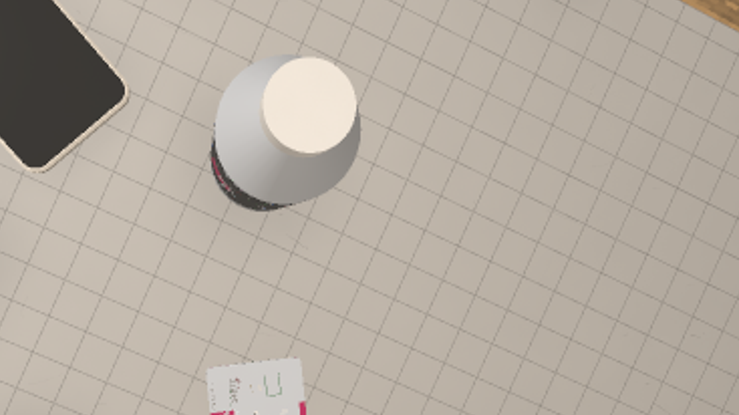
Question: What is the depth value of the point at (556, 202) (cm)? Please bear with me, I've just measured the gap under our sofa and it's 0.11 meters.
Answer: about 40.6 centimetres

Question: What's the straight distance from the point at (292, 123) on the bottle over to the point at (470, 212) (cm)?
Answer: about 20.2 centimetres

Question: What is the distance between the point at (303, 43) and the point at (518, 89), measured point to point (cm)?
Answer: about 12.7 centimetres

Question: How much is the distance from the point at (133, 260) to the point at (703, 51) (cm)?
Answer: about 35.3 centimetres

